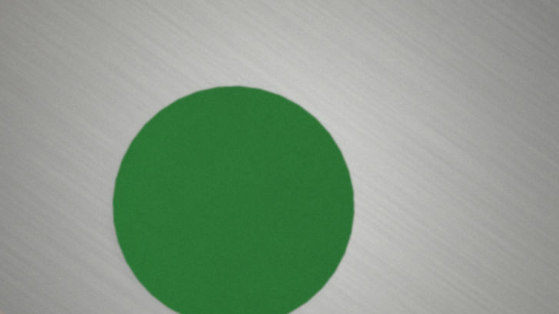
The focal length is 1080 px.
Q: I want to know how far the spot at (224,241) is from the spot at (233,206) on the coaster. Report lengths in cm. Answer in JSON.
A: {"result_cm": 1.3}
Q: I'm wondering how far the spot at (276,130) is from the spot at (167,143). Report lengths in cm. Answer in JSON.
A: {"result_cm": 4.1}
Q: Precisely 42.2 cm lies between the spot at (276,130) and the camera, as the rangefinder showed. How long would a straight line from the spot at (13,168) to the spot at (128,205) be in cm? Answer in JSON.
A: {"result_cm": 4.8}
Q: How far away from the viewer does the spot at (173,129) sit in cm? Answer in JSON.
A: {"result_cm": 42}
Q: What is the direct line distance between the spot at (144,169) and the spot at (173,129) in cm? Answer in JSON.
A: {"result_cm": 1.9}
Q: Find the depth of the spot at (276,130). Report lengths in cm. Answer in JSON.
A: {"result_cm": 42.2}
